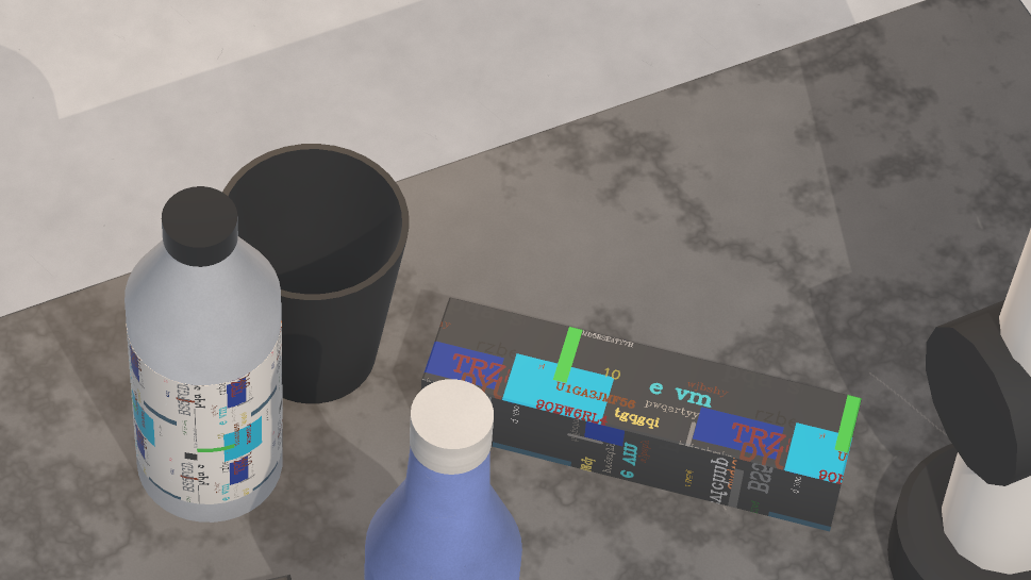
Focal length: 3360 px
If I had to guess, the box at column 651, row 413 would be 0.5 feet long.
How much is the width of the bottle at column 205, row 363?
0.2 feet
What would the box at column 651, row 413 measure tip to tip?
0.6 feet
